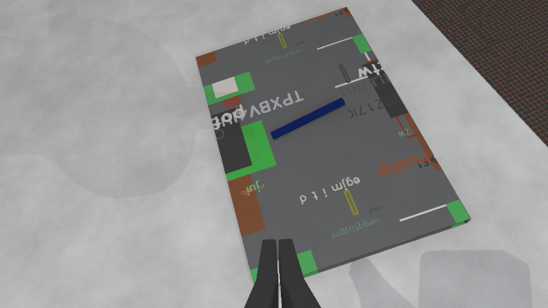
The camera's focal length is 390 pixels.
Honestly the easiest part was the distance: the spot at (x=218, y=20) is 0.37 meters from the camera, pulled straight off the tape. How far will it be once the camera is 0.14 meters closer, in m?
0.23 meters

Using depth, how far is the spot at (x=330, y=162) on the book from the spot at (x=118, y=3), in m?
around 0.294 meters

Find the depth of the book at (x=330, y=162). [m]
around 0.271 meters

